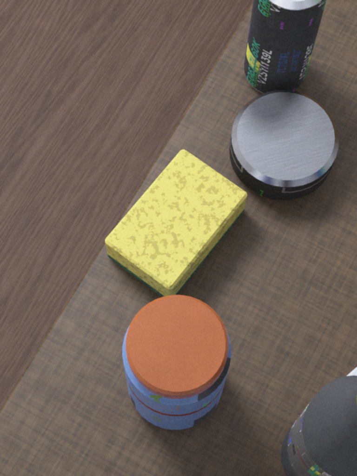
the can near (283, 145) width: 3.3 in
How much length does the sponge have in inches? approx. 4.1 in
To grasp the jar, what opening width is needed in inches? approx. 2.7 in
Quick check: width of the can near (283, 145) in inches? 3.3 in
